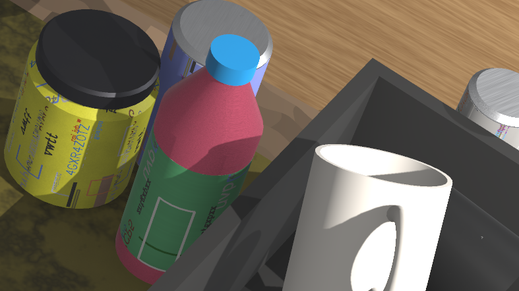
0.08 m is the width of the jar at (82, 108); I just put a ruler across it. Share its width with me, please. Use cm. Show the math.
Physical size ≈ 8.0 cm, as given
No estimate is needed, so the answer is 8.0 cm.
